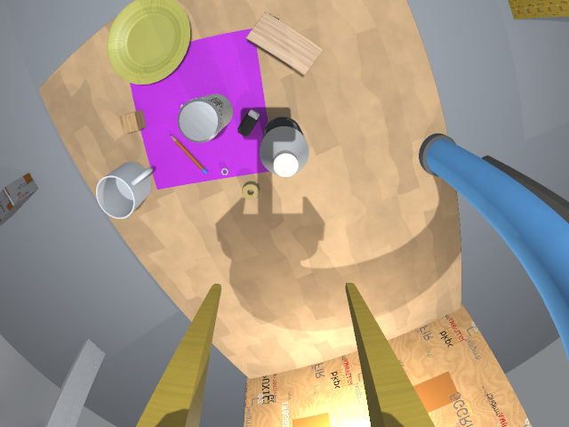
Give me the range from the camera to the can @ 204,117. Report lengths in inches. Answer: 14.5 inches
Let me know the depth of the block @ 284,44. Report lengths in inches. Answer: 15.6 inches
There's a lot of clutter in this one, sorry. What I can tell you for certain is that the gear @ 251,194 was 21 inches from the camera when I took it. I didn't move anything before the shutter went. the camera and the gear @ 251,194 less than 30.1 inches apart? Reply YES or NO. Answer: YES
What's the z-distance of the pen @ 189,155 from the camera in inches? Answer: 19.6 inches
